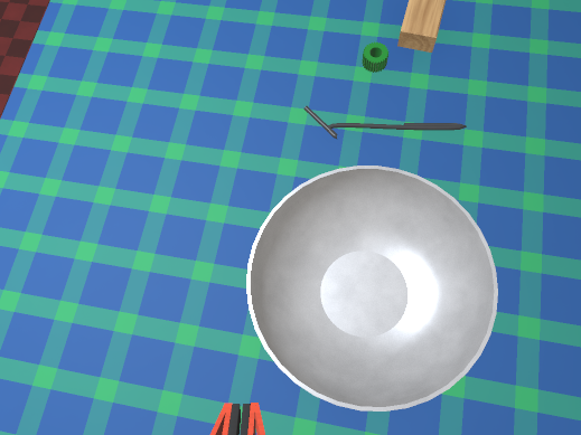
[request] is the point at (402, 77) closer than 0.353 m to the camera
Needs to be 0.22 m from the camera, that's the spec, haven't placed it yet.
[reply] No.
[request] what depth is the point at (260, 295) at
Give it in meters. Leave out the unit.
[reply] 0.401
